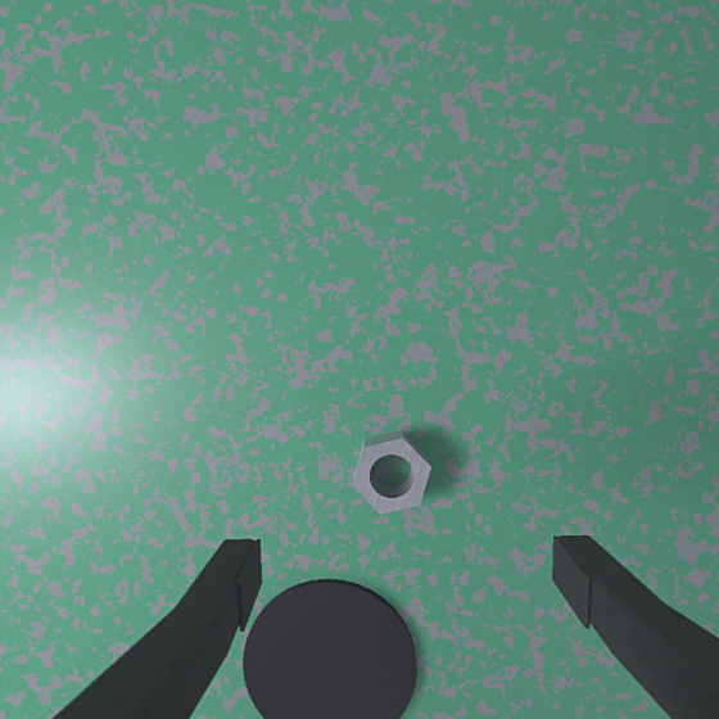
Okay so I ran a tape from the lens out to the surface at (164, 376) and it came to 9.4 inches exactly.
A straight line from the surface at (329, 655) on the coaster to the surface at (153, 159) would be 10.1 inches long.
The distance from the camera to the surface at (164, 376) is 9.4 inches.
